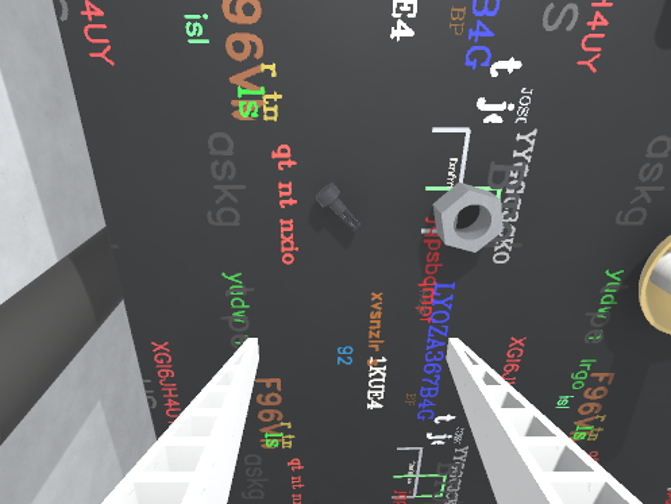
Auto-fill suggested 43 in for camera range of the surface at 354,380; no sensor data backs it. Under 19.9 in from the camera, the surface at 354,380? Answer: Yes
